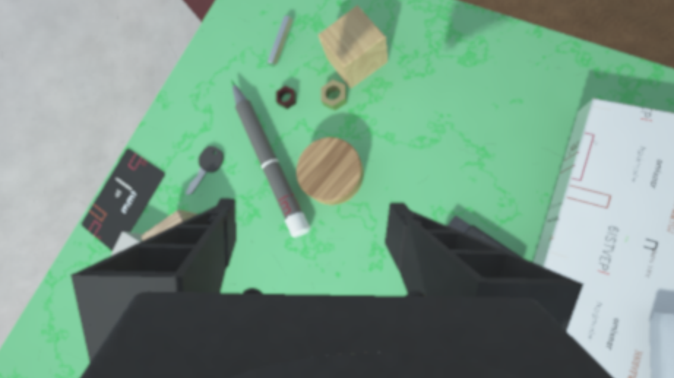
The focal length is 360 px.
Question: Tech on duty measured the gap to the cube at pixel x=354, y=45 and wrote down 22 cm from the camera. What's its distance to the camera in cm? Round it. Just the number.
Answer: 22

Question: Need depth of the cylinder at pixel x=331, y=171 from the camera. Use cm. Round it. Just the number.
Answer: 22

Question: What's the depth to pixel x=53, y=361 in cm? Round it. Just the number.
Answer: 25

